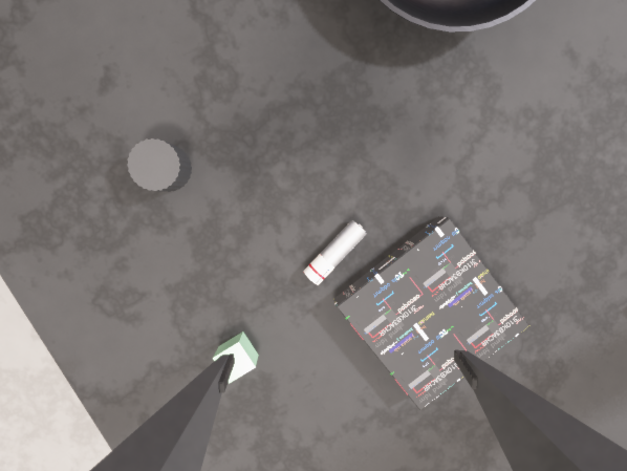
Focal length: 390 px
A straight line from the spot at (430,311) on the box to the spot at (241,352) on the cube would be 0.13 meters long.
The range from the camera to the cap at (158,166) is 0.24 meters.
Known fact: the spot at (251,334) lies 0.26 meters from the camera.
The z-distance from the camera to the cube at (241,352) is 0.24 meters.
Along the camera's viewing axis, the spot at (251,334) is 0.26 meters out.
